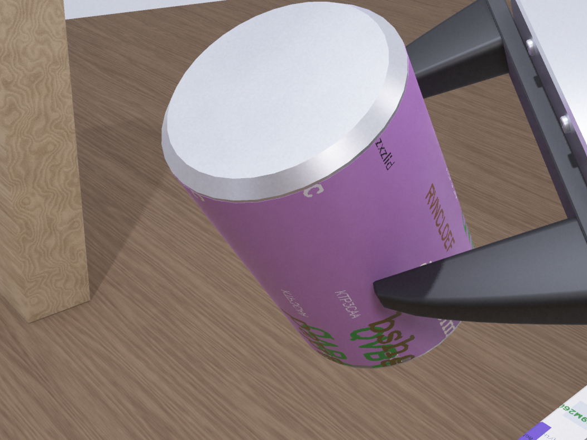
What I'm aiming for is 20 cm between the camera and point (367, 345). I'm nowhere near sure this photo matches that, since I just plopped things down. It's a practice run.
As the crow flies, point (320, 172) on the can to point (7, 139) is 161.3 cm.
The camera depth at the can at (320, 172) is 19.1 cm.
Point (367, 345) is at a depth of 25.6 cm.
